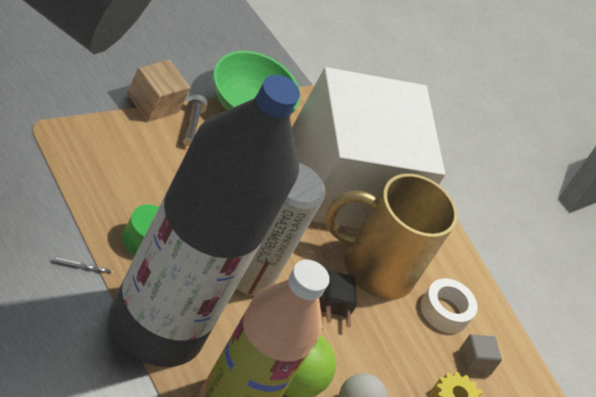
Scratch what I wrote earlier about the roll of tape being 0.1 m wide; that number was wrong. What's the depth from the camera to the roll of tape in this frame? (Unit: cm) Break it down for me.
Physical size ≈ 4.9 cm
Edge pixels: (427, 291), (470, 321)
Size in the image = √((470 - 427)² + (321 - 291)²) = 52 px
Focal length ≈ 1970 px
Depth = focal length × physical size / size in the image = 1970 × 4.9 / 52 = 185.6 cm
